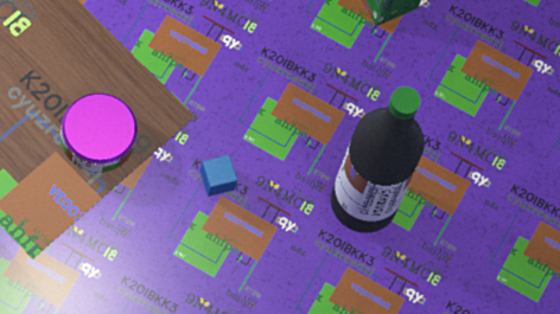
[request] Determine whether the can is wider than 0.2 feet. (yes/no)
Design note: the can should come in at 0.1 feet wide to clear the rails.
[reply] Yes
